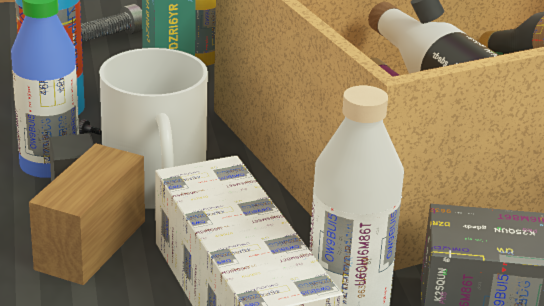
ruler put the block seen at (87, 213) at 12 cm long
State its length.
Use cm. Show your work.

Actual span ≈ 12.0 cm (from the question)
No estimate is needed, so the answer is 12.0 cm.
